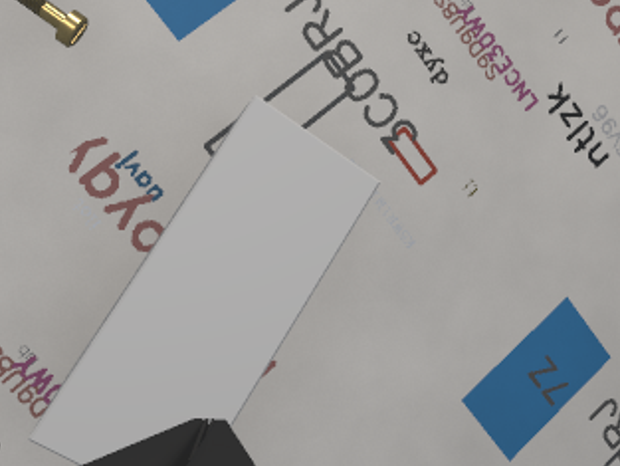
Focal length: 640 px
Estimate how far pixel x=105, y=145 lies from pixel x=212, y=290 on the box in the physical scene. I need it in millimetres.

70 mm

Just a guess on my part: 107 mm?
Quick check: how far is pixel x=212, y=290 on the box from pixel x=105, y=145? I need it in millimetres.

70 mm

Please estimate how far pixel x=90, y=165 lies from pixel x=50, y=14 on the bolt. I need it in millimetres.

48 mm

